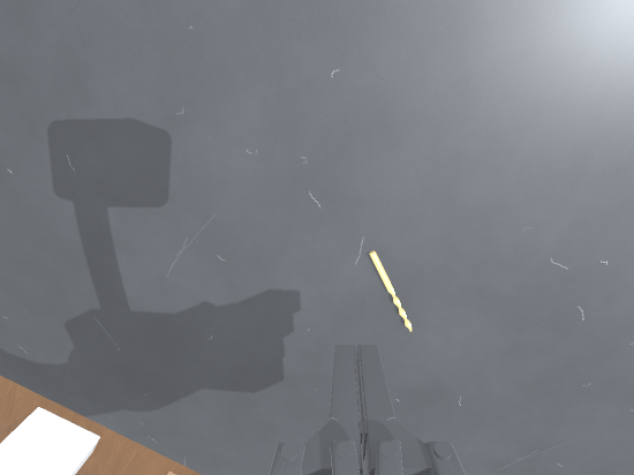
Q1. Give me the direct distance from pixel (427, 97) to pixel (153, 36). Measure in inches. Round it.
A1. 5 in

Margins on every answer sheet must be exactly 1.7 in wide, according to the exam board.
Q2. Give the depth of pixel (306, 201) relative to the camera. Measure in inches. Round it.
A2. 7 in

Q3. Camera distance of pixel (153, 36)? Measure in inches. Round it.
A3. 6 in

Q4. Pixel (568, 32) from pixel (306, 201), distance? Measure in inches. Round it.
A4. 5 in

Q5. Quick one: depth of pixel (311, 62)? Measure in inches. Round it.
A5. 6 in

